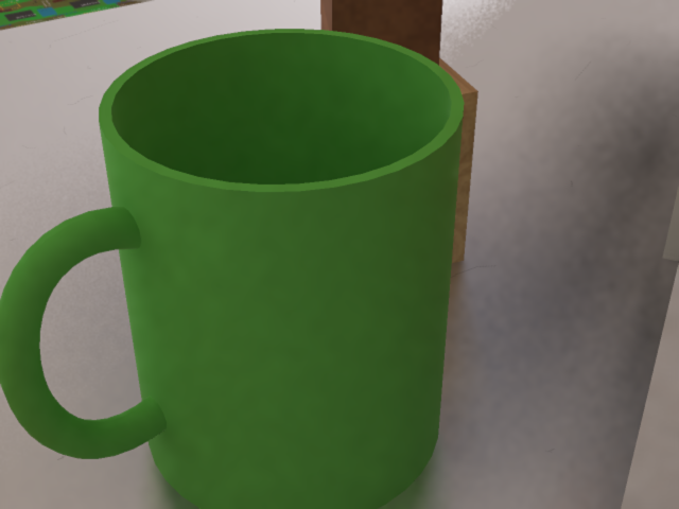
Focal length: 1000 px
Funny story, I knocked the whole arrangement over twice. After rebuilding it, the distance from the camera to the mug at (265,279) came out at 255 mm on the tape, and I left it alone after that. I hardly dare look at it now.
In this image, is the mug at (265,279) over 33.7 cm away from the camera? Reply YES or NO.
NO
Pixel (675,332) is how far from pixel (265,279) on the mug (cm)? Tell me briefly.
10.4 cm
